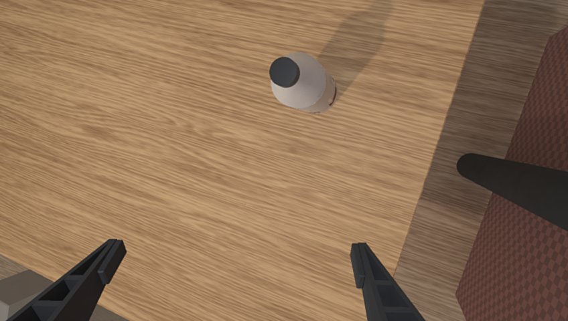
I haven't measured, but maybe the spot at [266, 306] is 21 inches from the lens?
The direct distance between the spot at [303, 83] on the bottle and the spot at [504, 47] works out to 41.6 inches.
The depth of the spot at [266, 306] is 22 inches.
